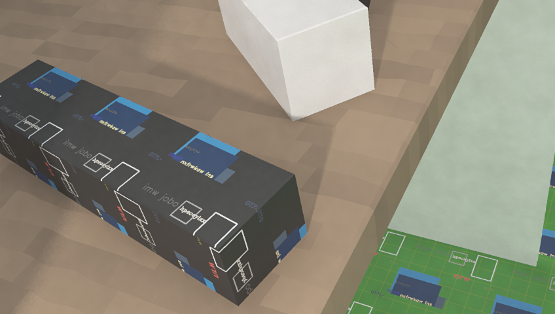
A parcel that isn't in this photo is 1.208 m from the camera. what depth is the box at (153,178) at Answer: It's roughly 0.272 m from the lens.
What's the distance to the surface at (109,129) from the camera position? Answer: I'd say 0.303 m.
